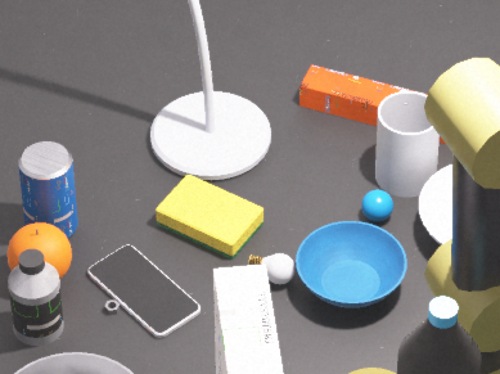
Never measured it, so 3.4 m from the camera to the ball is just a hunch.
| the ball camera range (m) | 2.83 |
